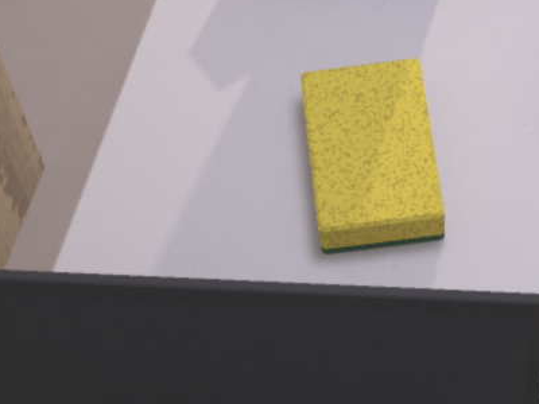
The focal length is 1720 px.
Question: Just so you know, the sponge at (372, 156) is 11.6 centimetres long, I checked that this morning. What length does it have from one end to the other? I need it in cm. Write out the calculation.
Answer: True size = 11.6 cm (from the question)
There's nothing to calculate: the length is 11.6 cm.
